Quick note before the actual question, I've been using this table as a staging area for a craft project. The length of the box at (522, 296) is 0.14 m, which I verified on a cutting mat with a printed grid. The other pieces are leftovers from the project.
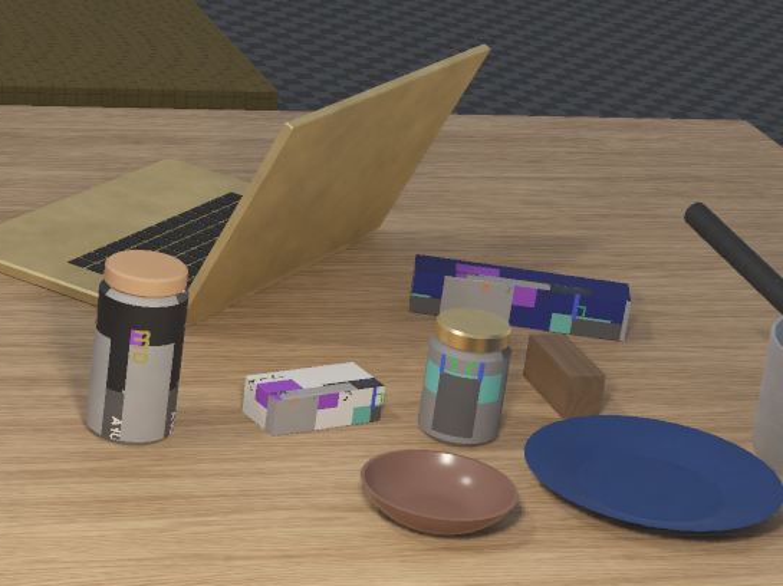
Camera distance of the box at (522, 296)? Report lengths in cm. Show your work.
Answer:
Physical span ≈ 14.0 cm (as stated)
Edge pixels: (413, 283), (627, 313)
Span in pixels = √((627 − 413)² + (313 − 283)²) = 216 px
Focal length ≈ 2640 px
Distance from the camera = focal length × physical span ÷ span in pixels = 2640 × 14.0 ÷ 216 = 171.1 cm
